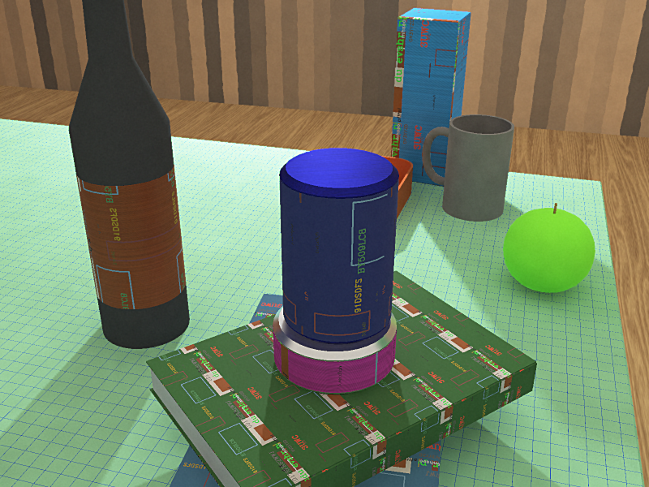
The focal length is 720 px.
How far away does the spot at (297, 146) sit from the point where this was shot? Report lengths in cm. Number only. 282.4
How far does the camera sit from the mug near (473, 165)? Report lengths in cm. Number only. 79.9
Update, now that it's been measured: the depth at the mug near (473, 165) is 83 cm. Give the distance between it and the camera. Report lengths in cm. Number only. 83
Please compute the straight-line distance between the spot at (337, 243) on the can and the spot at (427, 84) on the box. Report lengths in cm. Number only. 51.6
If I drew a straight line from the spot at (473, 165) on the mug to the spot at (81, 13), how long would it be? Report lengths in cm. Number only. 309.4
